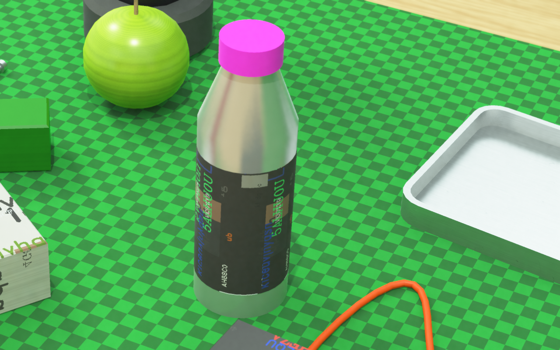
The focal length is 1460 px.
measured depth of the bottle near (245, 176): 68.4 centimetres
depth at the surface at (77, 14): 97.8 centimetres
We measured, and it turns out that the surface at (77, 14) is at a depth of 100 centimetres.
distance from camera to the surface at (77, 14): 100 centimetres
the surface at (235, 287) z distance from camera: 74 centimetres
